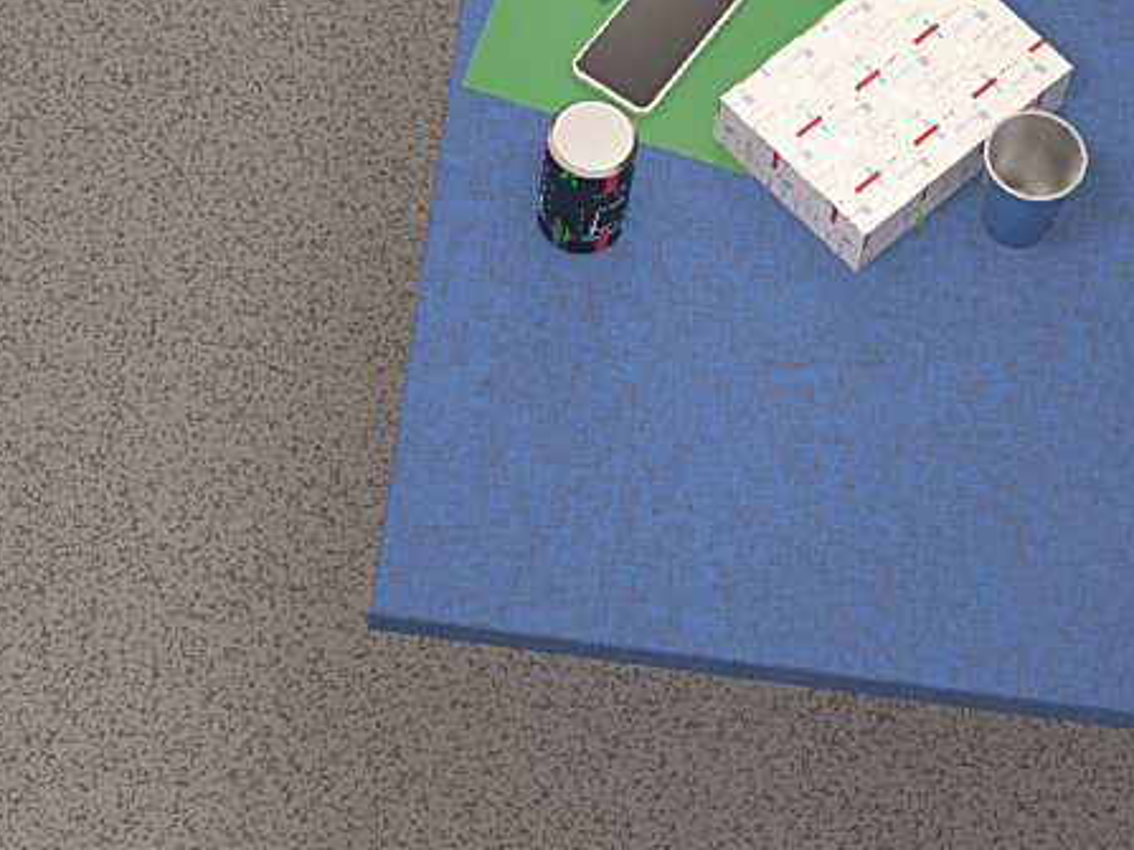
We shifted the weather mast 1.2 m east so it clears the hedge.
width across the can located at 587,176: 0.06 m
